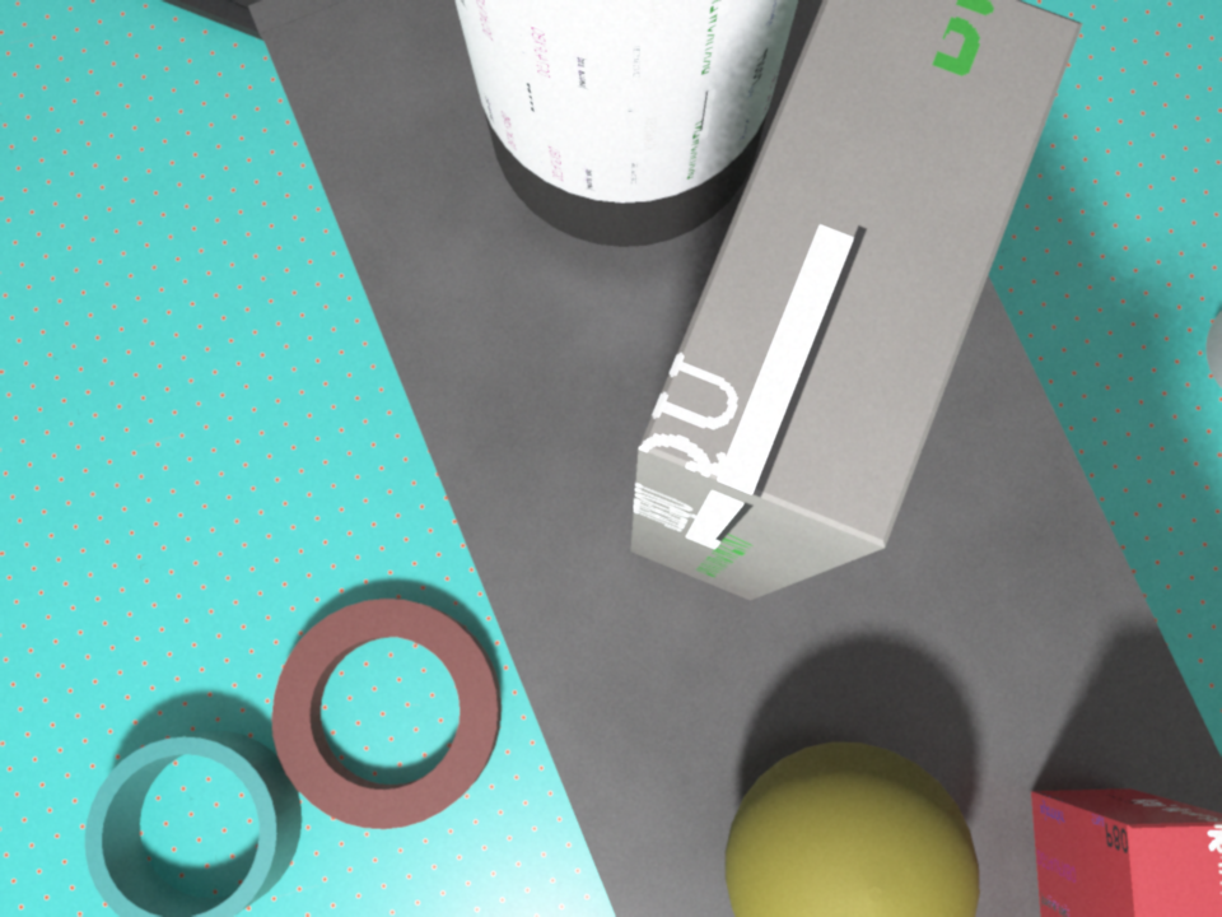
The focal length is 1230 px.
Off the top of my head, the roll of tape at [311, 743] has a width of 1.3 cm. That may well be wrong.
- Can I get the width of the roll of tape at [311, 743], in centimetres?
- About 11.5 cm
